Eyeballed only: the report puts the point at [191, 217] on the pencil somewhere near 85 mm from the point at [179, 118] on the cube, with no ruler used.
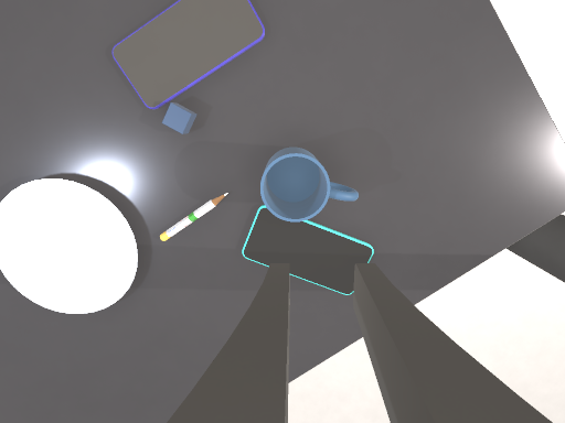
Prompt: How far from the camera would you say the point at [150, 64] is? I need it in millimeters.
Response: 359

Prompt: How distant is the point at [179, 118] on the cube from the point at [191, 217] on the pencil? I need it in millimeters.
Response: 117

